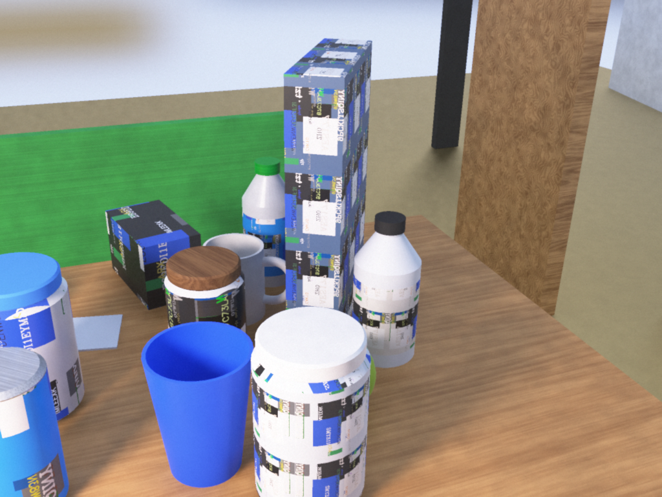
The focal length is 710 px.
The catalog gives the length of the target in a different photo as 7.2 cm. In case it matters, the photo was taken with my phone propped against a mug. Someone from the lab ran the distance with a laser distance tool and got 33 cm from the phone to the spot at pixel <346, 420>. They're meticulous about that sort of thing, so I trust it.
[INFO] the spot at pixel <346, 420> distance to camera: 33 cm
